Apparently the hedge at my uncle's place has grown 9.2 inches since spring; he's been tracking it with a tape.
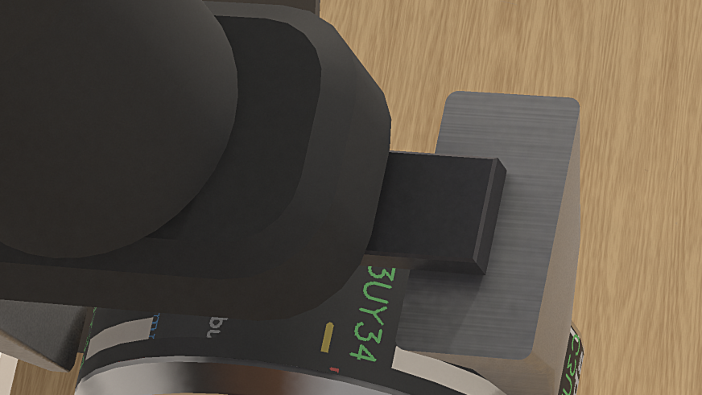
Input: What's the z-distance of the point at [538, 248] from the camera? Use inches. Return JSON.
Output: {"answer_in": 25.6}
